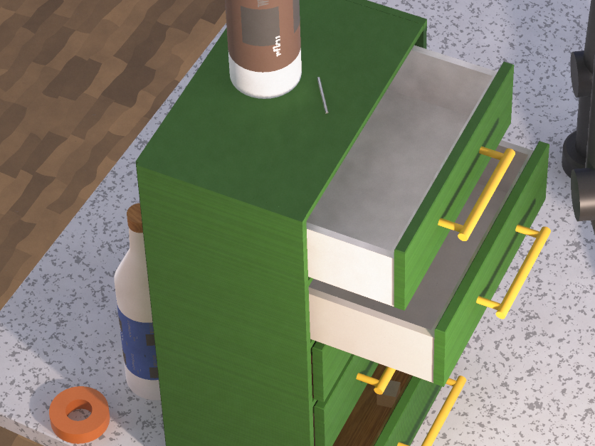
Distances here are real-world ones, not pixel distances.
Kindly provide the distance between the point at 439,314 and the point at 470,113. 0.7 feet.
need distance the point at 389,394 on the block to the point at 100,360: 1.2 feet.
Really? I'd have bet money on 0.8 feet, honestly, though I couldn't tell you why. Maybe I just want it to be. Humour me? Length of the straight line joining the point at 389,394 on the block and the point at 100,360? 1.2 feet.
